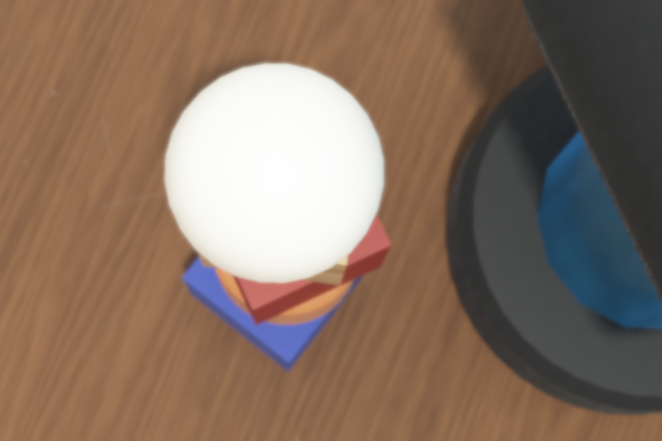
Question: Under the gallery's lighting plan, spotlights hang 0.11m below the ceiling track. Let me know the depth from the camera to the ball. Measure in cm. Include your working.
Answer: Real size ≈ 4.1 cm
Edge pixels: (191, 104), (358, 243)
Size in pixels = √((358 − 191)² + (243 − 104)²) = 217 px
Focal length ≈ 1350 px
Depth = focal length × real size ÷ size in pixels = 1350 × 4.1 ÷ 217 = 25.5 cm
